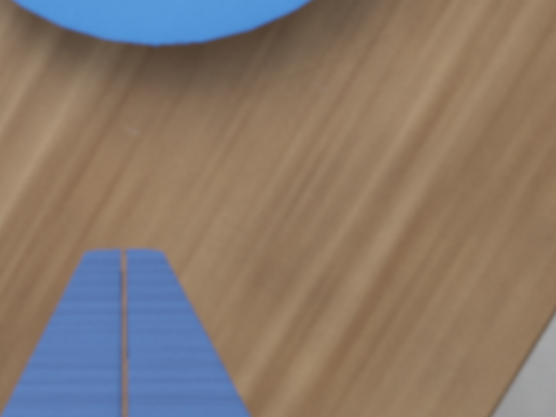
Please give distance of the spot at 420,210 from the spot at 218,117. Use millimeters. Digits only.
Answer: 59
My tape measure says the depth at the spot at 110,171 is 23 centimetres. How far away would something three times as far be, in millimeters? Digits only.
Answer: 690
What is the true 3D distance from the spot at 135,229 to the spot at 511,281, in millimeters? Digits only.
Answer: 99
